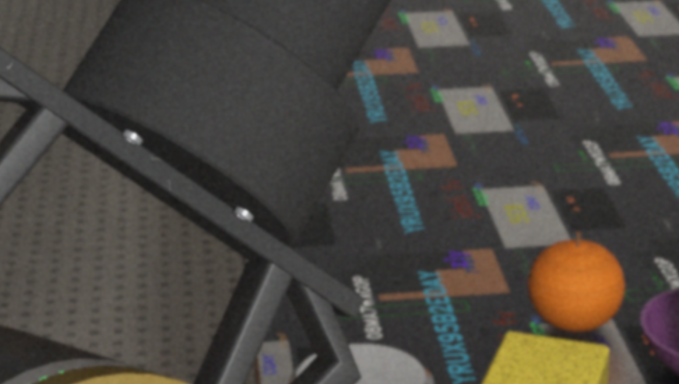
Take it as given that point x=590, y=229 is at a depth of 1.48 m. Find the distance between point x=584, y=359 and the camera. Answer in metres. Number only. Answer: 1.197
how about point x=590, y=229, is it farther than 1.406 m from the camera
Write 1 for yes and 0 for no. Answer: 1
